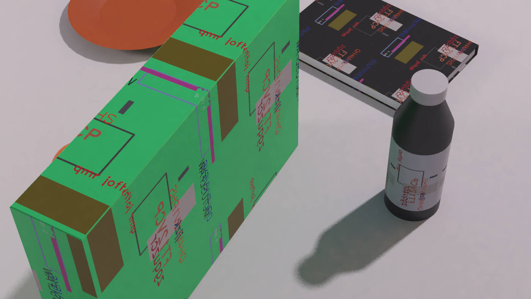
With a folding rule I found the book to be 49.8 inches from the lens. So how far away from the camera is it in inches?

49.8 inches.

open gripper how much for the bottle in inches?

2.6 inches.

